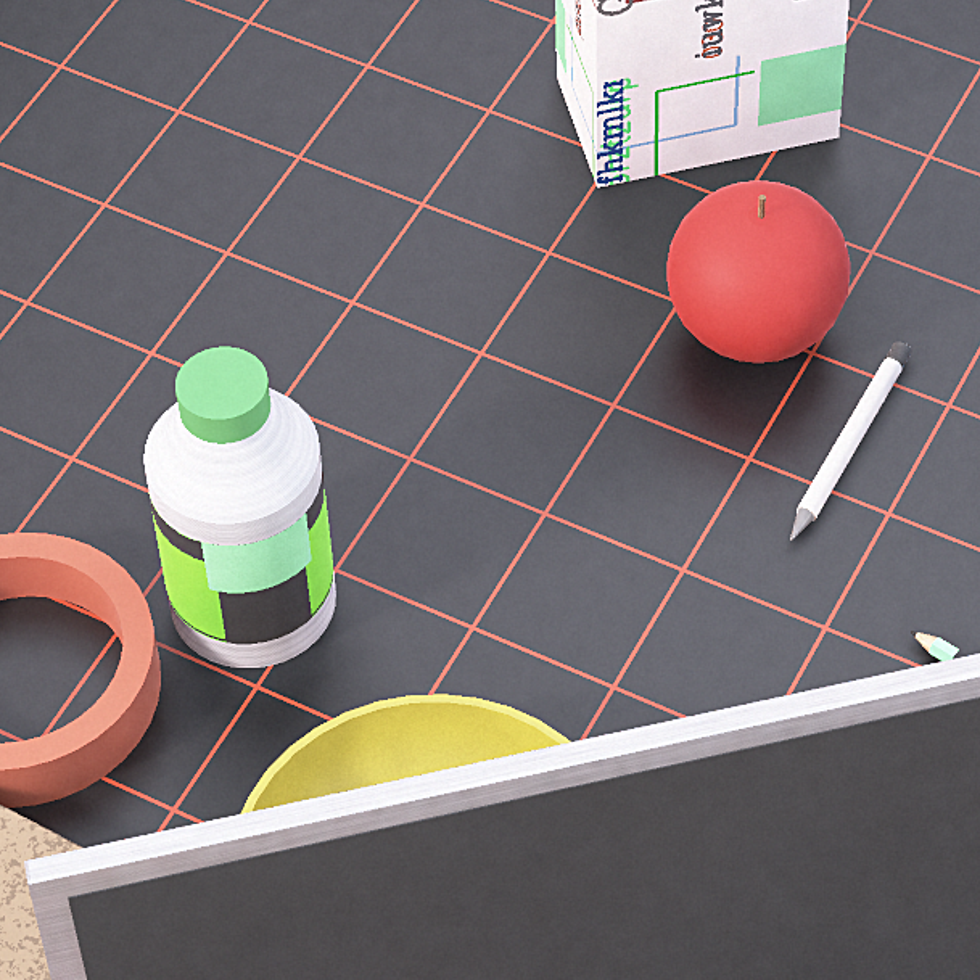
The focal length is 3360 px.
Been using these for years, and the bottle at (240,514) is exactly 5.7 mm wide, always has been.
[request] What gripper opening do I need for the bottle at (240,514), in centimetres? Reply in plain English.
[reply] I think there's been a mix-up: it looks like 5.7 centimetres, not 5.7 mm.
